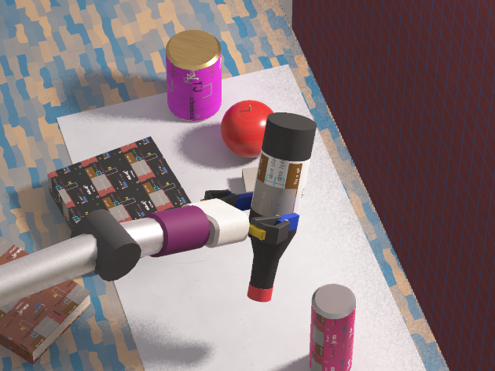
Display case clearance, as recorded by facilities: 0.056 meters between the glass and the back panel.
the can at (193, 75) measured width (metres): 0.07
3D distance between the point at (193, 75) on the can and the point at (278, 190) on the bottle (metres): 0.34
